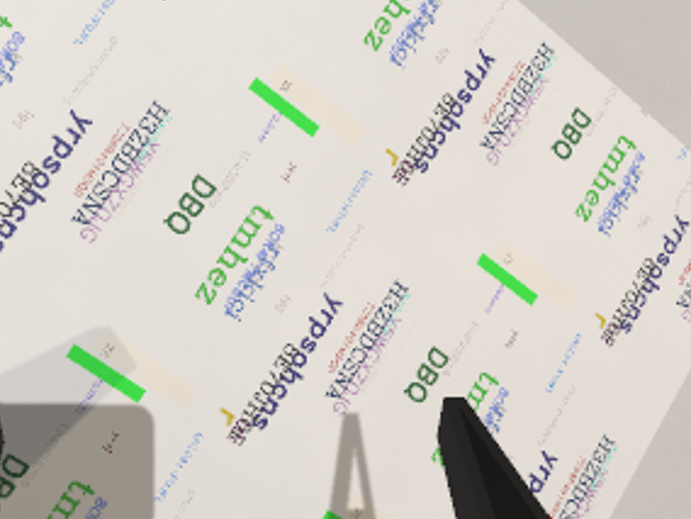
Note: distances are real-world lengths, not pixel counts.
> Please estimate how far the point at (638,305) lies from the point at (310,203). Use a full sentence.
From the point at (638,305) to the point at (310,203) it is 93 mm.
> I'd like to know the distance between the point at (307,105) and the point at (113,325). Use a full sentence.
The distance from the point at (307,105) to the point at (113,325) is 65 mm.
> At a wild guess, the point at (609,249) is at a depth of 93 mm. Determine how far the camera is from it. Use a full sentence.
The camera sees the point at (609,249) at a depth of 243 mm.
